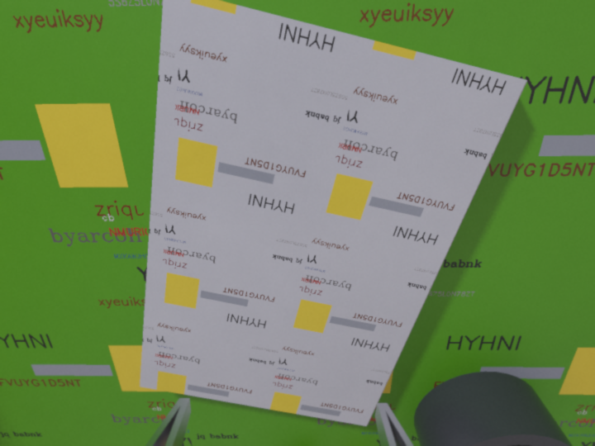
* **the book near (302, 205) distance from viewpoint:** 19.1 cm
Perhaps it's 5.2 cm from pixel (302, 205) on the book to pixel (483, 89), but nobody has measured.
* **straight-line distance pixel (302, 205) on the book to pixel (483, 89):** 10.1 cm
